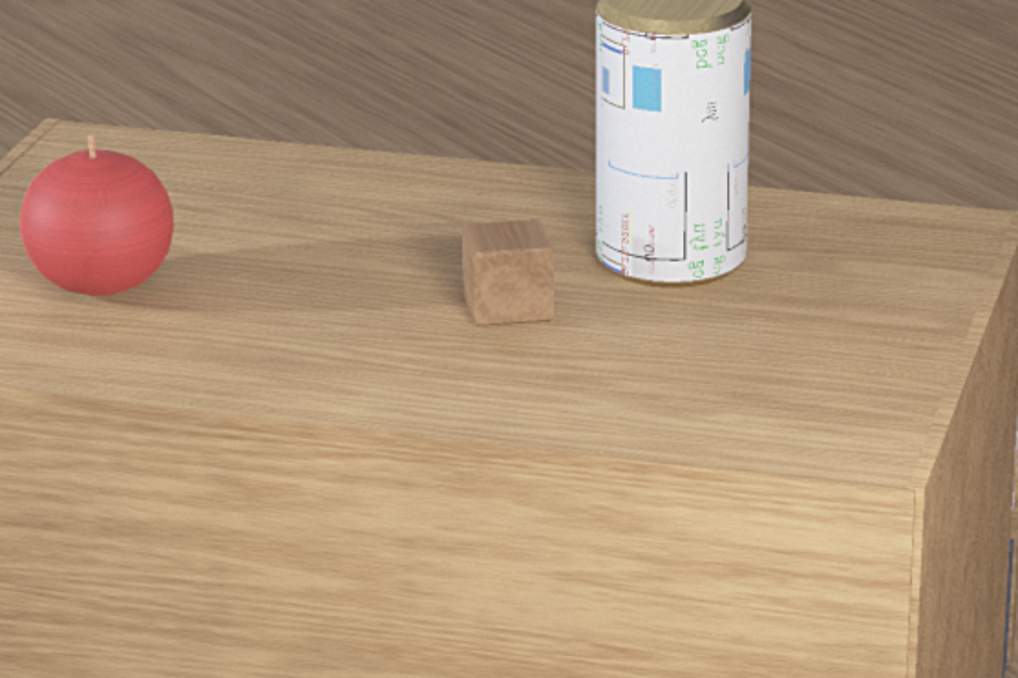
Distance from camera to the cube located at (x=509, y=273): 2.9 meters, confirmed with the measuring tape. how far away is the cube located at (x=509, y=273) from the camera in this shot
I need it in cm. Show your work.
Distance from the camera ≈ 290.0 cm (from the question)
No estimate is needed, so the answer is 290.0 cm.
